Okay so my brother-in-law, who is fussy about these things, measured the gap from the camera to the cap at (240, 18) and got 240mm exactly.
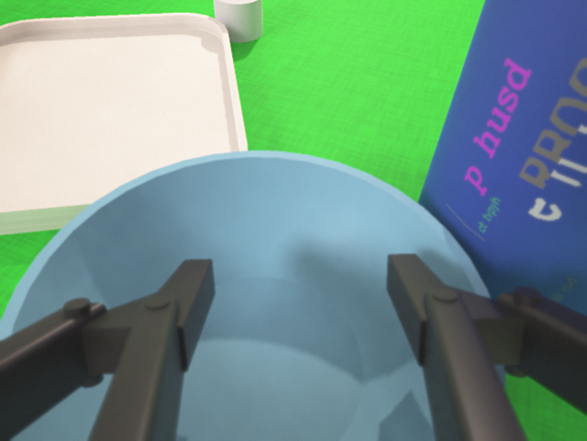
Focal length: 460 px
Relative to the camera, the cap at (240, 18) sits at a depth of 240mm.
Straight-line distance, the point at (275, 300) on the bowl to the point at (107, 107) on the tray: 122mm.
